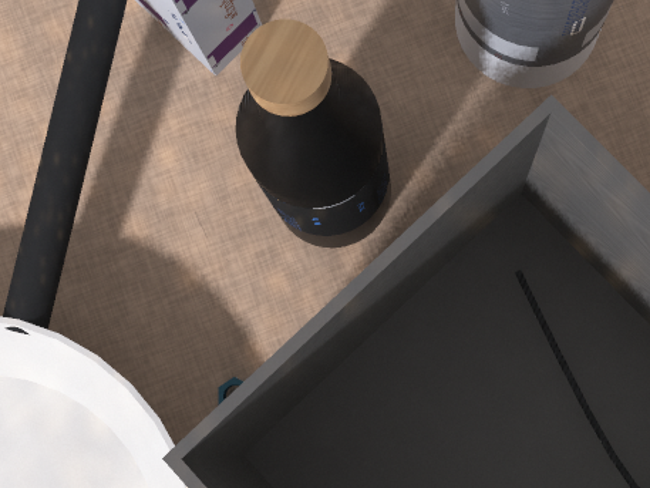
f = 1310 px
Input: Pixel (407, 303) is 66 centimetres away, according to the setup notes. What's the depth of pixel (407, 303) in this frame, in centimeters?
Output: 66 centimetres
